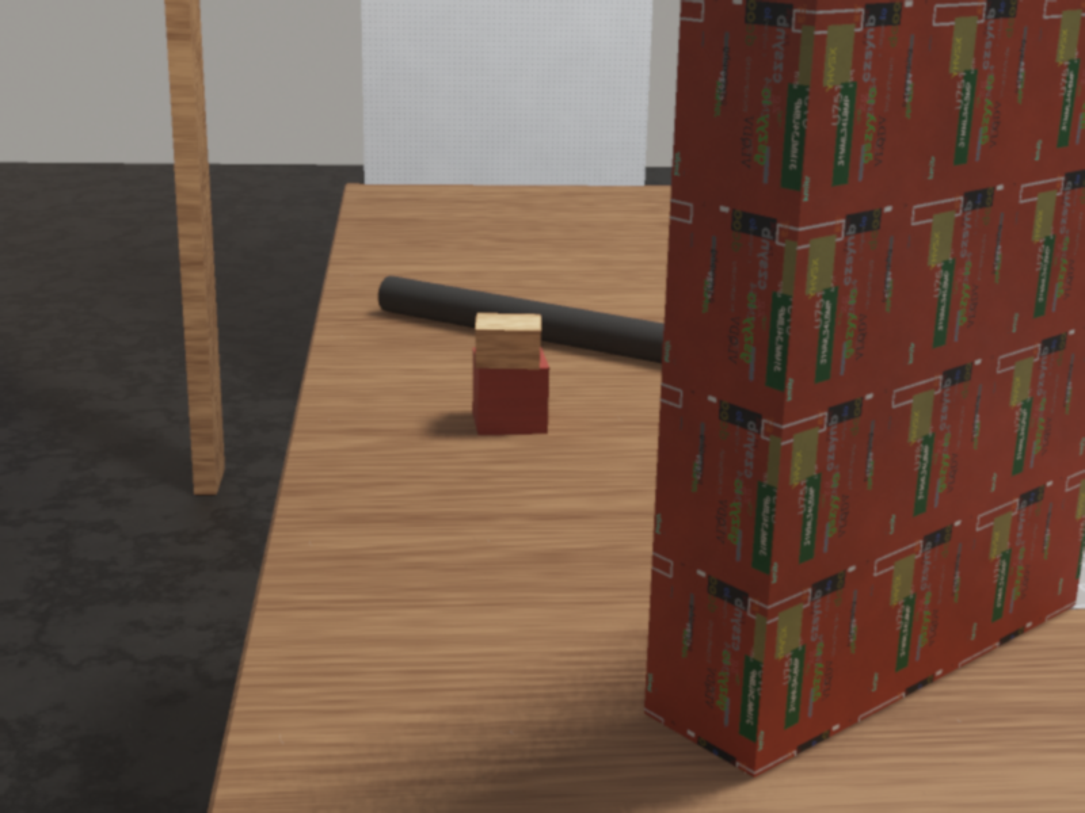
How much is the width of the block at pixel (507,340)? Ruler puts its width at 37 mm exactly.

37 mm.

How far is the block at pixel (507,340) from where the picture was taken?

857 mm.

